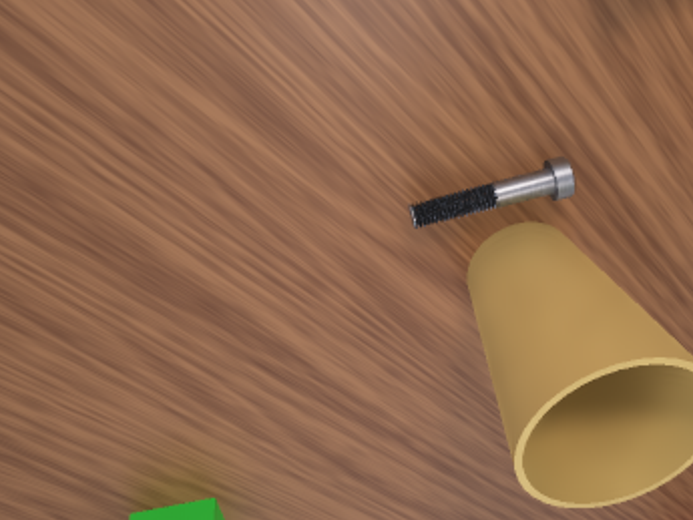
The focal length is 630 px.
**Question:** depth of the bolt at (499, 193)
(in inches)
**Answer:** 10.6 inches

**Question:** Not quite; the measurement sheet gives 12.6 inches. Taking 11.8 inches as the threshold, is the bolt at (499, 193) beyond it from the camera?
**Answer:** yes

